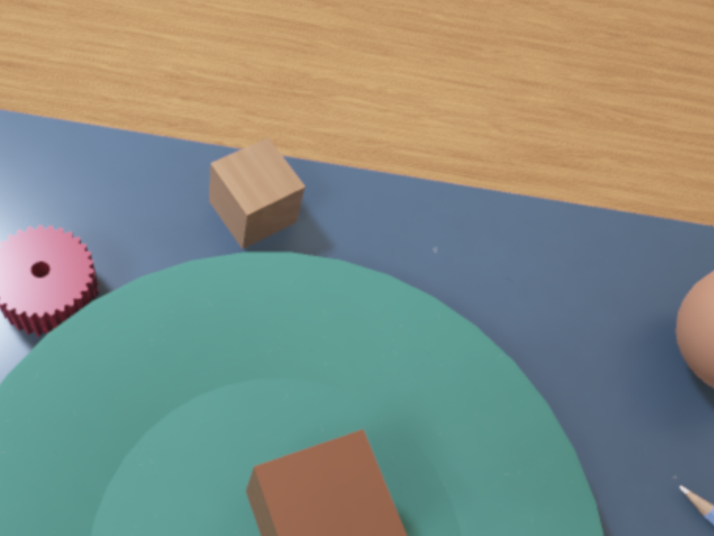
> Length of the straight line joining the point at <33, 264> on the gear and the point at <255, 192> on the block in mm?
99 mm
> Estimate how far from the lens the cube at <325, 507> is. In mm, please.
262 mm
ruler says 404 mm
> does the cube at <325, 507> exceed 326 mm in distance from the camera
Yes
